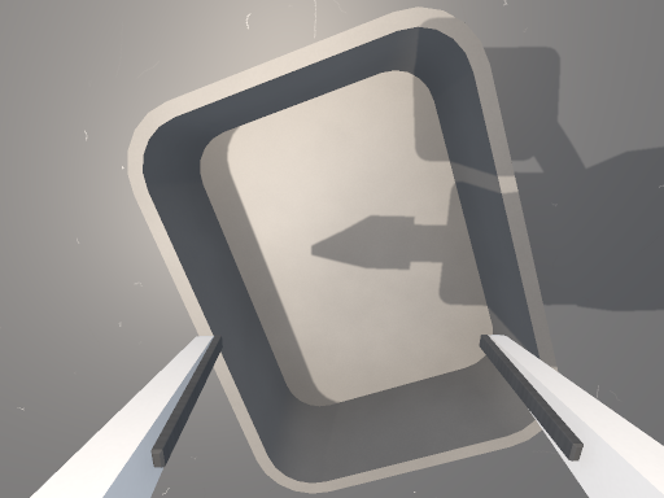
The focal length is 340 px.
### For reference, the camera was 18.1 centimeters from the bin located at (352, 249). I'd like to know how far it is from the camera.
Using the given value, 18.1 centimeters.

